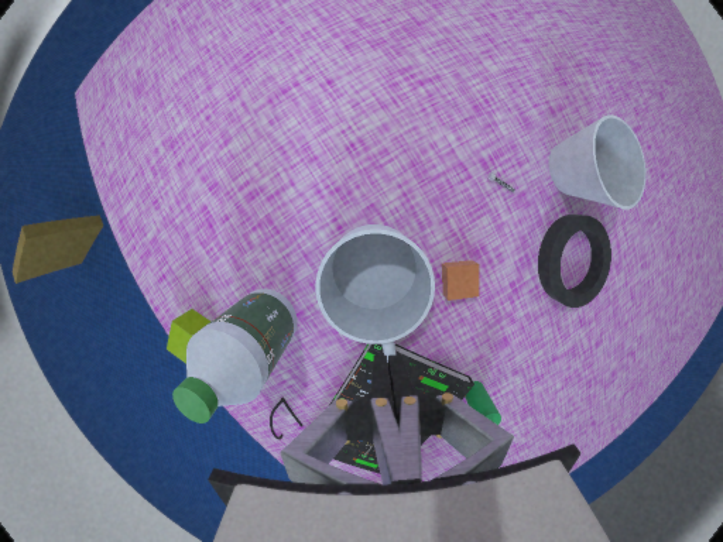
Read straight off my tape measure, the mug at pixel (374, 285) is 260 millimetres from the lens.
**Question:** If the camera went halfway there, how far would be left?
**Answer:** 130 millimetres

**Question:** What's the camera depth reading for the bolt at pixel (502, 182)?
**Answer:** 231 millimetres

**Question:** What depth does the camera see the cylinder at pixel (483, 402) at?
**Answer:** 246 millimetres

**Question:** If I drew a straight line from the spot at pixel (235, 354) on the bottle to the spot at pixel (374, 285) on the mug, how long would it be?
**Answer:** 143 millimetres

